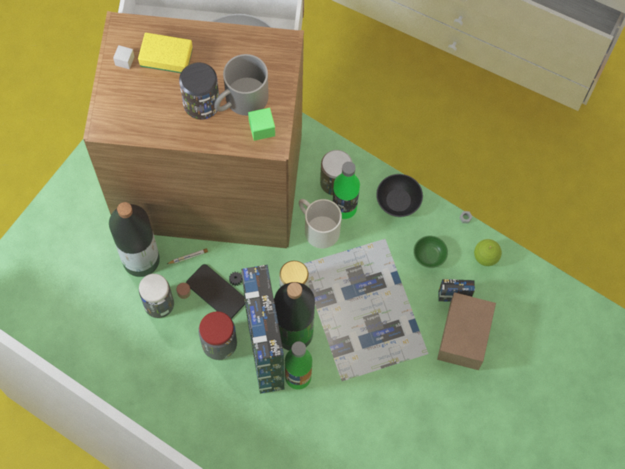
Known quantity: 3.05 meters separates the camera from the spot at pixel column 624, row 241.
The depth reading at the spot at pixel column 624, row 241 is 3.05 meters.
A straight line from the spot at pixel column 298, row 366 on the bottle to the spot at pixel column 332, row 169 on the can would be 0.4 meters long.
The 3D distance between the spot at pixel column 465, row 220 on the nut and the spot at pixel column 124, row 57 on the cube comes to 0.74 meters.
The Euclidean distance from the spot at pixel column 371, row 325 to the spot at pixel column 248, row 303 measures 0.32 meters.
